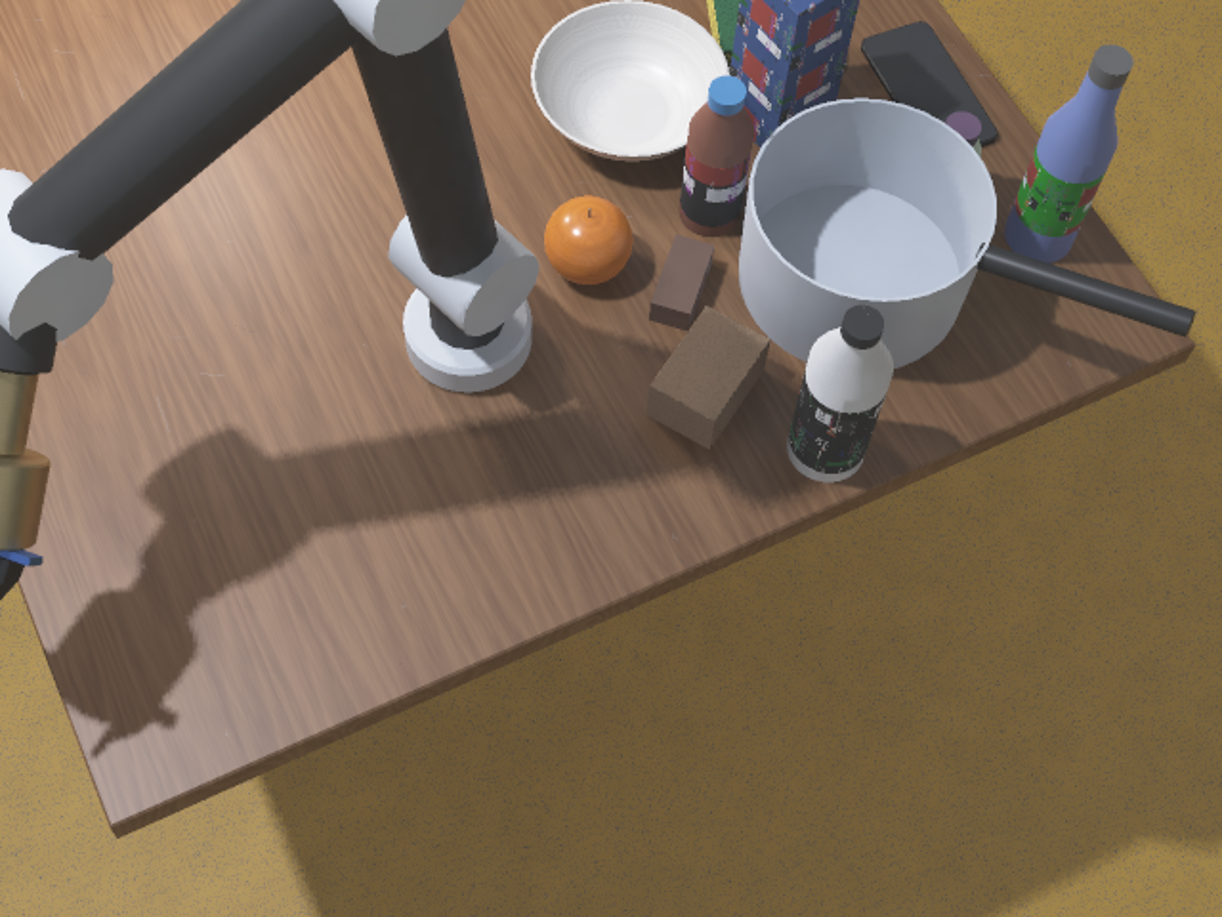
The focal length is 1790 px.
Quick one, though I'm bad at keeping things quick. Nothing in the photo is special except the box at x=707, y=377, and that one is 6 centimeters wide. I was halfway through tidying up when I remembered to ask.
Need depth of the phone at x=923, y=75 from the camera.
148 centimeters
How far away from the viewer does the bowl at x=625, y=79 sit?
147 centimeters
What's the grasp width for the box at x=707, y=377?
6 centimeters
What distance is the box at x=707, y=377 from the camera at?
129 centimeters
